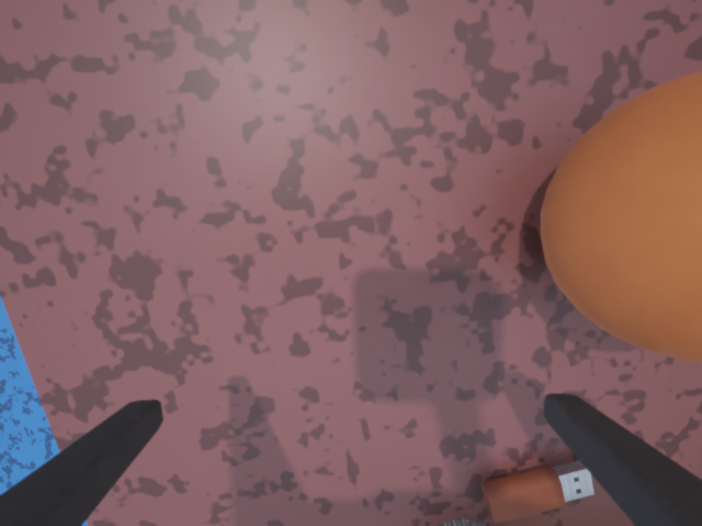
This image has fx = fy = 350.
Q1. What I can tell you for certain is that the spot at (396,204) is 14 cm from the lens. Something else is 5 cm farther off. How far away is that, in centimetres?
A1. 19 cm

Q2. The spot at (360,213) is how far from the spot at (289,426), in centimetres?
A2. 10.2 cm

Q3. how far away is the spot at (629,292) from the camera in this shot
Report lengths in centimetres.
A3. 8.7 cm

